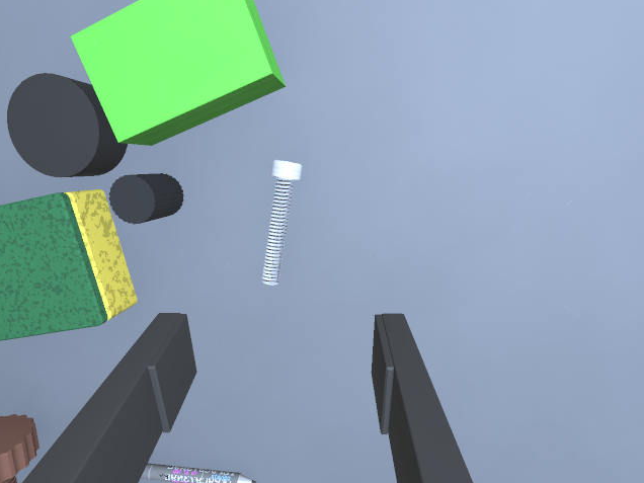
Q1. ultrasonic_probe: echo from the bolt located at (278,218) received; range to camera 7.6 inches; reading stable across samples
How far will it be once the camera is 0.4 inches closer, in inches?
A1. That would be 7.2 inches.

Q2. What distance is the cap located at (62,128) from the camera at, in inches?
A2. It's 7.2 inches away.

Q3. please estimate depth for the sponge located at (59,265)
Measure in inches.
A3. 7.4 inches from the camera.

